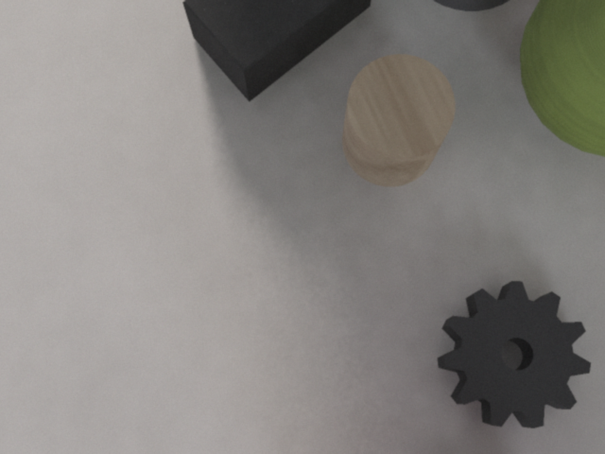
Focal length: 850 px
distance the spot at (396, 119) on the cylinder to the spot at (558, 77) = 59 millimetres
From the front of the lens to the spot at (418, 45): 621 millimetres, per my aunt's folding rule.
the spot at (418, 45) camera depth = 621 millimetres
